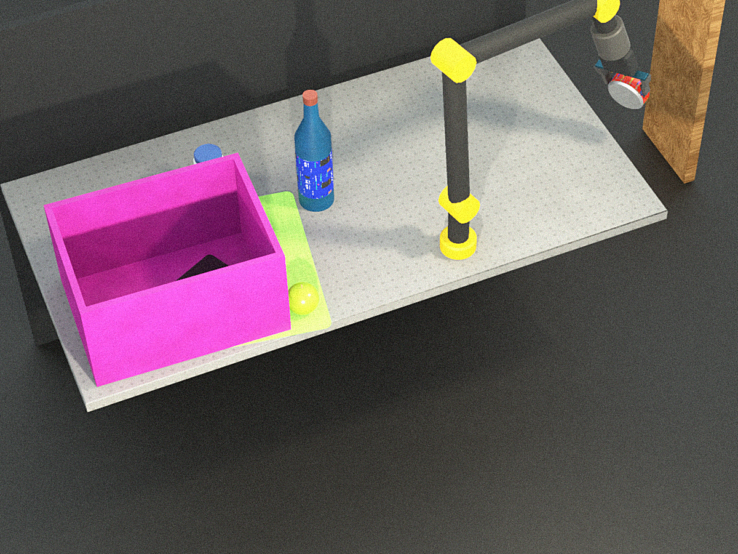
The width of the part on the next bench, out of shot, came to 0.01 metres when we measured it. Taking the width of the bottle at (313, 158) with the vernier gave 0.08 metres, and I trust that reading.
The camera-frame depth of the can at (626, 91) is 3.79 metres.
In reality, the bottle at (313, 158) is 0.08 metres wide.
